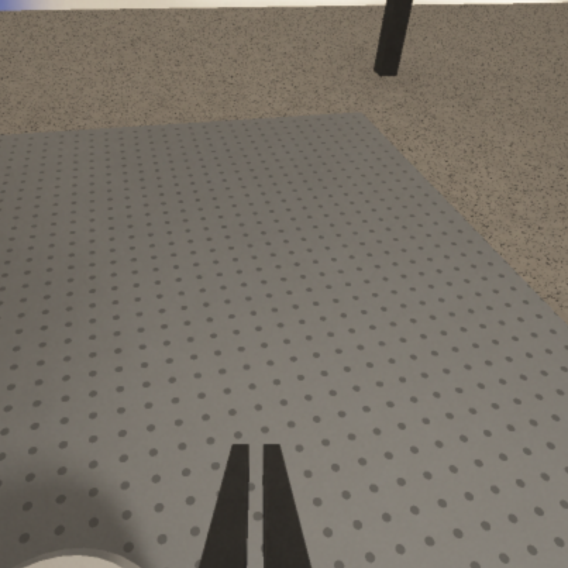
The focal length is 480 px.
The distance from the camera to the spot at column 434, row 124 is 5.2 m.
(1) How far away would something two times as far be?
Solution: That comes to 10.4 m.
